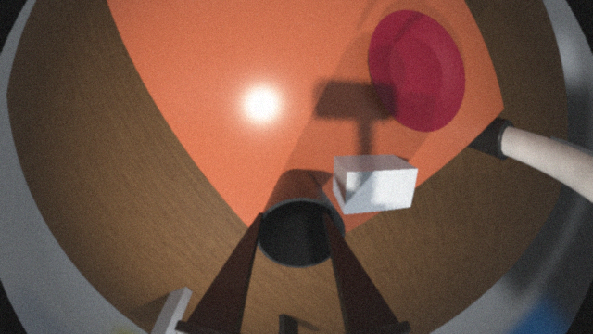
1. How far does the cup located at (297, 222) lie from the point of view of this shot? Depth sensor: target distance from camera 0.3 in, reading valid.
About 9.8 in, going by the photo. Is 0.3 in a typo?
